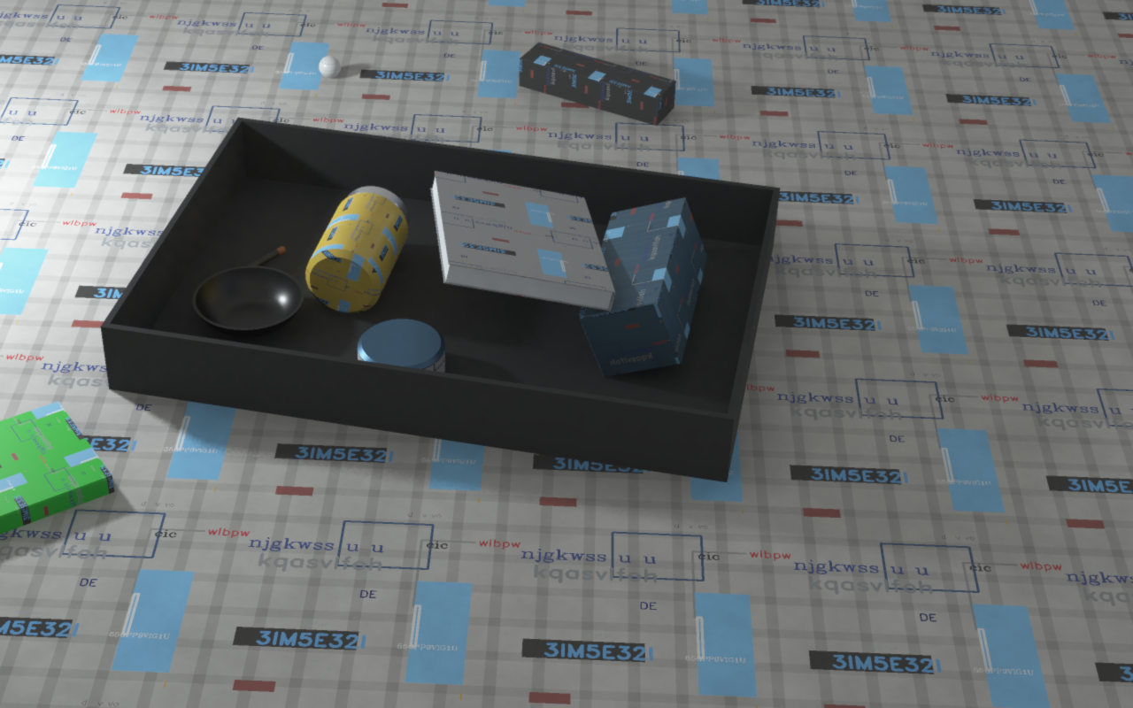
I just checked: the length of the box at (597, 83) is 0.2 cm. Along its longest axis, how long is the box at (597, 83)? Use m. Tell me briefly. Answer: Roughly 0.2 metres. The 0.2 cm figure must have the wrong number or unit.
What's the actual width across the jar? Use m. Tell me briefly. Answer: I'd put it at 0.08 metres.
